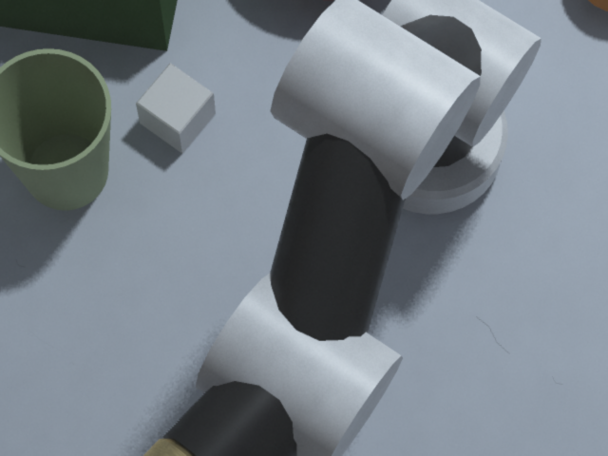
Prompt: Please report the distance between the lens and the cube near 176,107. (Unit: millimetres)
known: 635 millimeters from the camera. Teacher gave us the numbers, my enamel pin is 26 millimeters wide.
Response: Depth: 635 millimeters.

